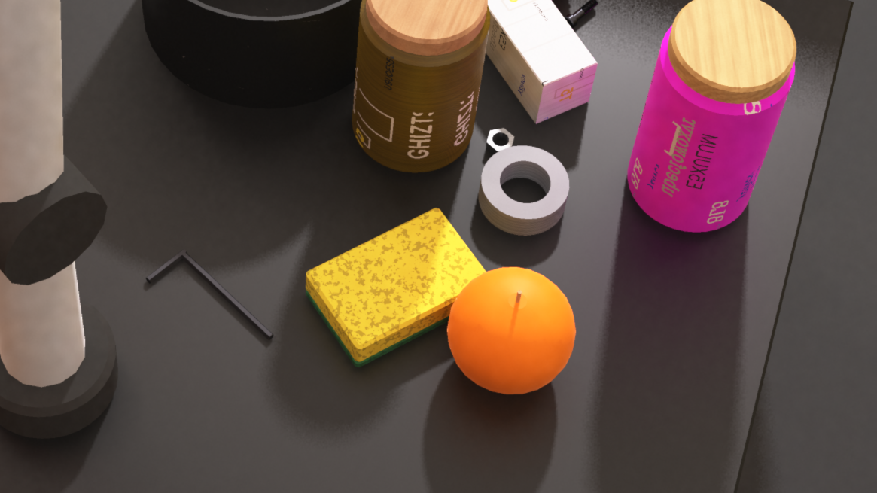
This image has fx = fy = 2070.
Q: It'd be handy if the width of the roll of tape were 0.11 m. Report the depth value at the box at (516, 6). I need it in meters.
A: about 1.34 m
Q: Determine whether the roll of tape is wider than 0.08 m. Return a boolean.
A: false
